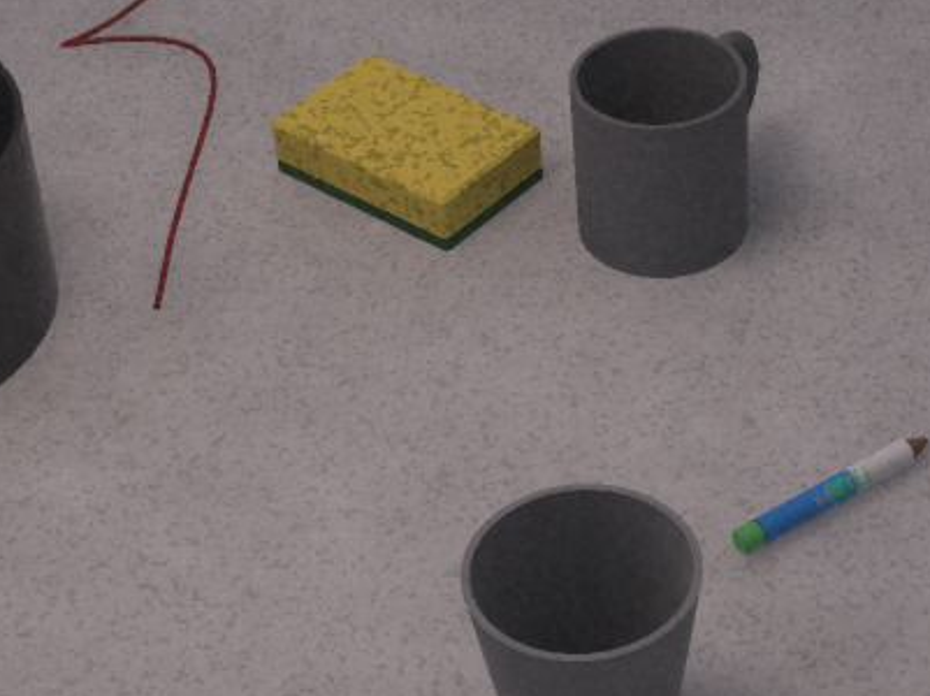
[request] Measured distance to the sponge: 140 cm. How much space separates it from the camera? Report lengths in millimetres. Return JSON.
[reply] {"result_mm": 1400}
